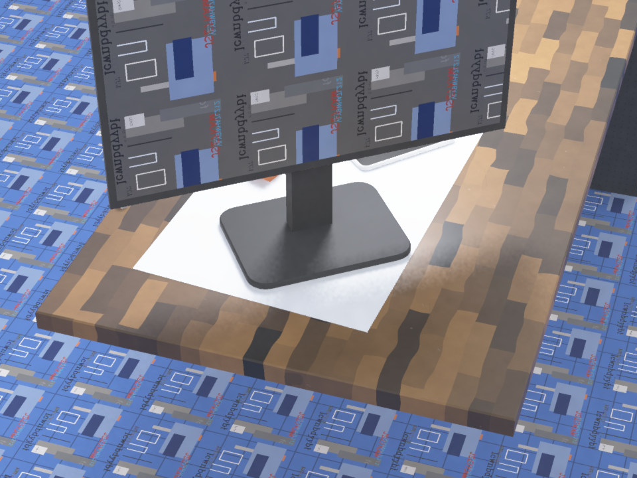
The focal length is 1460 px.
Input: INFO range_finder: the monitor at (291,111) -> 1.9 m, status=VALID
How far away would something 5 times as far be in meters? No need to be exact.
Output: 9.5 m
